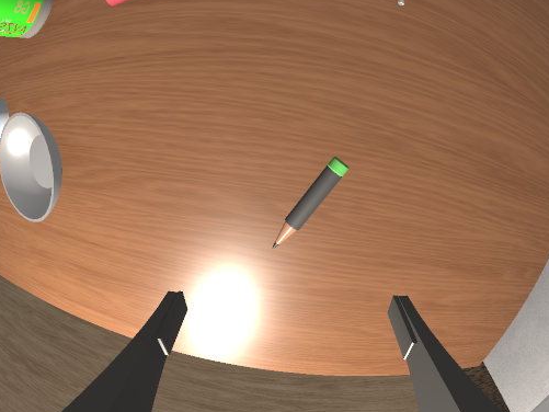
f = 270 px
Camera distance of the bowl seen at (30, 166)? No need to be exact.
Approx. 21 cm.

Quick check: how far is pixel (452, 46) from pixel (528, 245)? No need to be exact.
Approx. 23 cm.

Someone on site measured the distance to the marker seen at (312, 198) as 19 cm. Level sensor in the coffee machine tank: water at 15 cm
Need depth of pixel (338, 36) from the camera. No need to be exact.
Approx. 16 cm.

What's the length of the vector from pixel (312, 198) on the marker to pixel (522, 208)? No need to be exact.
Approx. 22 cm.

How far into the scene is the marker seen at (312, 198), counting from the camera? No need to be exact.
19 cm.

